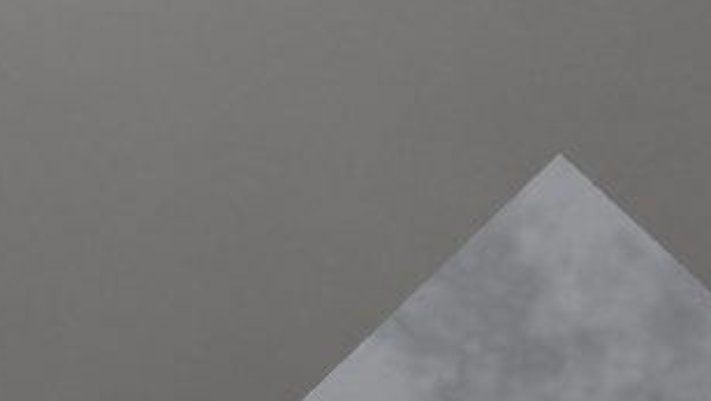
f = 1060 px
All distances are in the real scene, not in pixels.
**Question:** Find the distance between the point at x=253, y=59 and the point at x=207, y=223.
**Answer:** Roughly 0.02 meters

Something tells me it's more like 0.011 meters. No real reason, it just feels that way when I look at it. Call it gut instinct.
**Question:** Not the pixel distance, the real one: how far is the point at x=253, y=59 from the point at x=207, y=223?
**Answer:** Roughly 0.02 meters

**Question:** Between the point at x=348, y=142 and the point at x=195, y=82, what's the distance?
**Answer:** Roughly 0.018 meters

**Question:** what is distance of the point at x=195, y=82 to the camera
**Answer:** Roughly 0.114 meters

